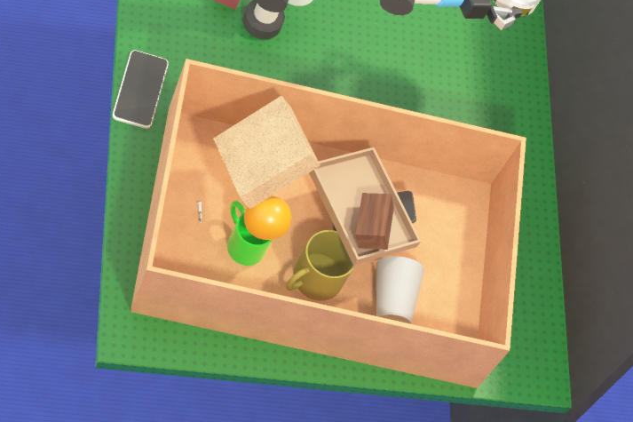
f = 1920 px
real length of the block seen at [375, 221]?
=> 0.3 ft
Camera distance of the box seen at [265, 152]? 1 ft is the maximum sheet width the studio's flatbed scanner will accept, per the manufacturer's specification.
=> 10.3 ft
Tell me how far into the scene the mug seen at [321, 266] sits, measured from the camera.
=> 10.8 ft
